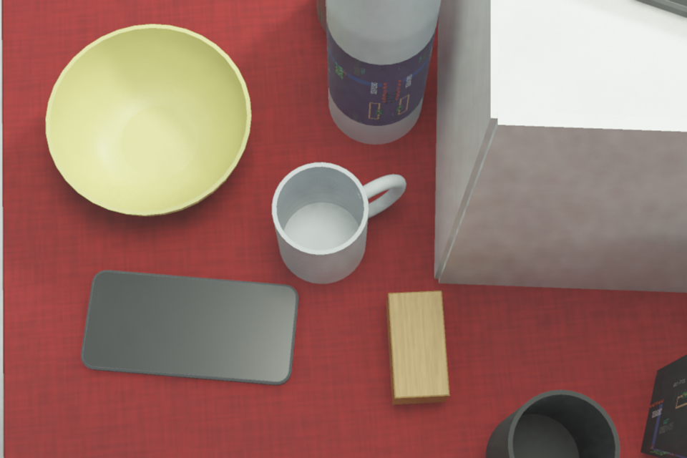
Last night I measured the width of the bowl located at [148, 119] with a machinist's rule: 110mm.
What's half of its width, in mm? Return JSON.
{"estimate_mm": 55}

